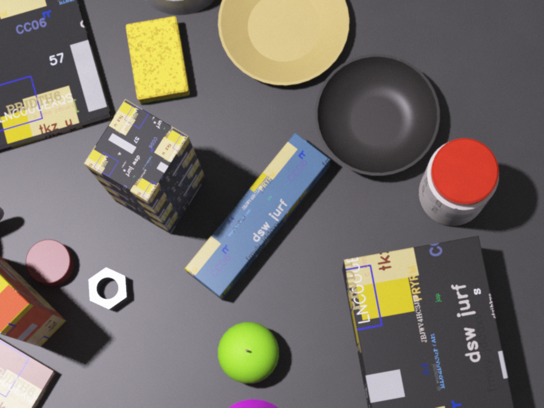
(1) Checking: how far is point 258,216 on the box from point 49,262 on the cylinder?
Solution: 0.23 m
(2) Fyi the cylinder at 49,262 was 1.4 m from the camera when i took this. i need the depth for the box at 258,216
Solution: 1.39 m
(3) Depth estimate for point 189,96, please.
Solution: 1.45 m
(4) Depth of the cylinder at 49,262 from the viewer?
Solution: 1.4 m
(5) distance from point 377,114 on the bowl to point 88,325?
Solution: 0.4 m
